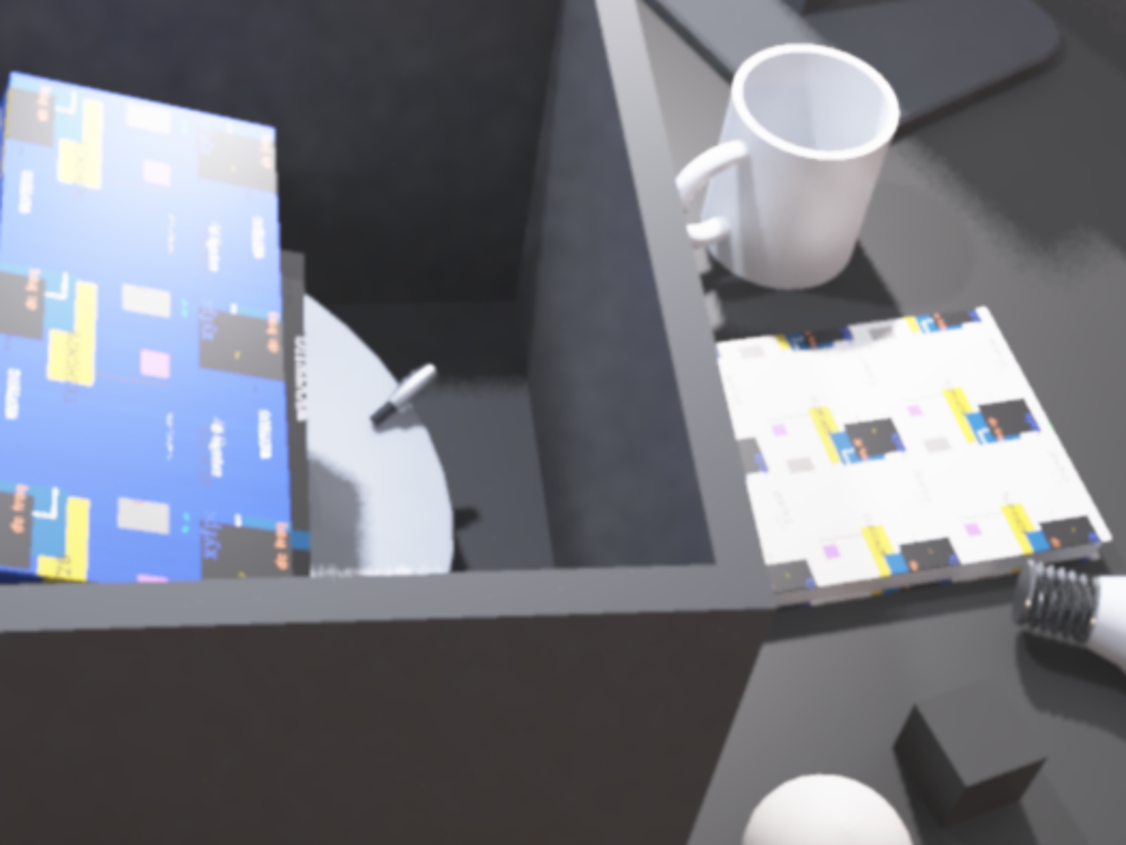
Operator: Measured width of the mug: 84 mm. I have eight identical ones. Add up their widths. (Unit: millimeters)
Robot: 672 mm
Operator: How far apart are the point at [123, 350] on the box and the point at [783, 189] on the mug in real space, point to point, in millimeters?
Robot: ~443 mm
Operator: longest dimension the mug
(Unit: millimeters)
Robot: ~134 mm
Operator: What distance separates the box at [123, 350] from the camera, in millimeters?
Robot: ~696 mm
